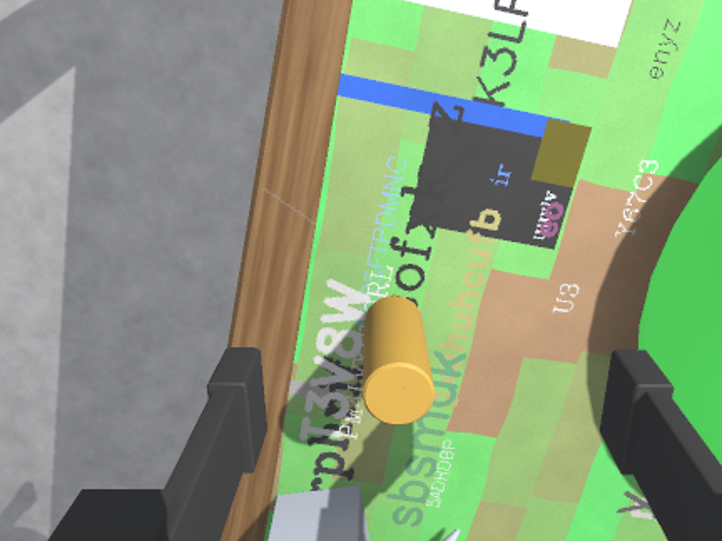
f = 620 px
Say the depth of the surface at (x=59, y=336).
About 129.5 centimeters.
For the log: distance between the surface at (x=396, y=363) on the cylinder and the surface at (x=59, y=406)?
It's about 136.8 centimeters.
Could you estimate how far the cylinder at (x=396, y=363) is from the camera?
Around 17.9 centimeters.
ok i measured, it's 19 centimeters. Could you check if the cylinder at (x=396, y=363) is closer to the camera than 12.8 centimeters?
No
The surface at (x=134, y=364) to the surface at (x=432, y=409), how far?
126.5 centimeters
